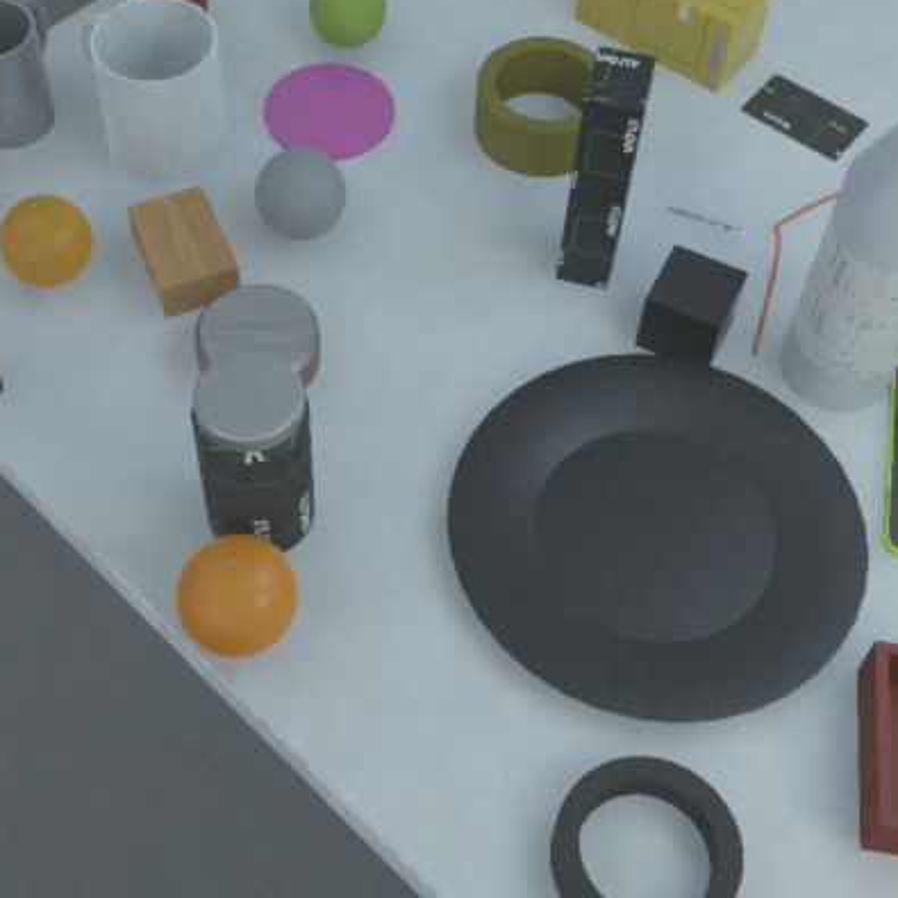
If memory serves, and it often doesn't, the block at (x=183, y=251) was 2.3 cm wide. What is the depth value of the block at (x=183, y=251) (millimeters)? 1082 millimetres
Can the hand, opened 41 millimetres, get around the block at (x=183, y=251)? No
